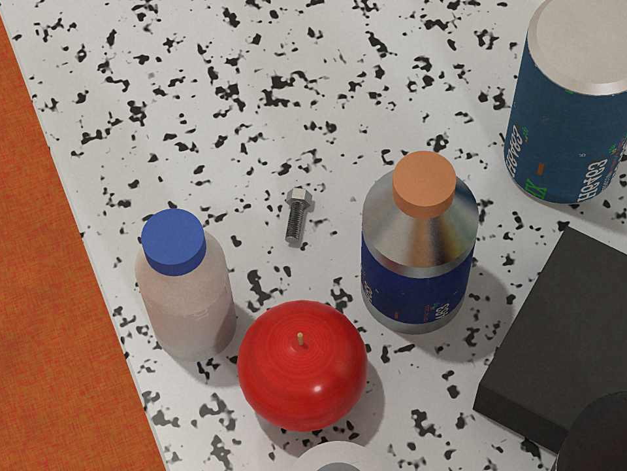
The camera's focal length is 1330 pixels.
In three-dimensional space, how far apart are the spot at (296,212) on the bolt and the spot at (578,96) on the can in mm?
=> Approx. 177 millimeters
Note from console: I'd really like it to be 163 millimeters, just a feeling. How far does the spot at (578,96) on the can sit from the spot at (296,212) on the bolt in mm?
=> Approx. 177 millimeters
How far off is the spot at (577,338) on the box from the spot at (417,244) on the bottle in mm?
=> Approx. 103 millimeters
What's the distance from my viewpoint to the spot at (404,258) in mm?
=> Approx. 646 millimeters
